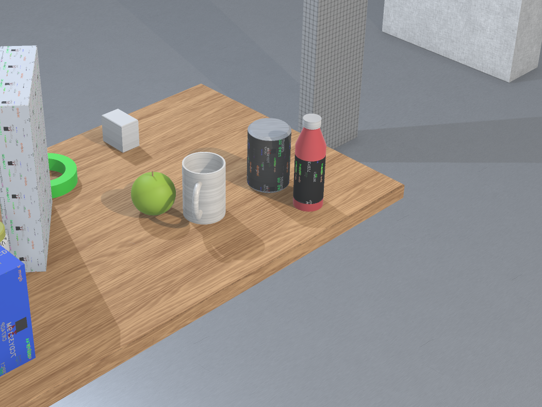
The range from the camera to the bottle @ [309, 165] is 1.82 m.
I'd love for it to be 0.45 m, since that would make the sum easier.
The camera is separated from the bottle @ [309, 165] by 1.82 m.
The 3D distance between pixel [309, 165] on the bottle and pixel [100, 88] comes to 1.87 m.
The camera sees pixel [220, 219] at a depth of 1.84 m.
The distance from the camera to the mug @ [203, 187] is 1.79 m.
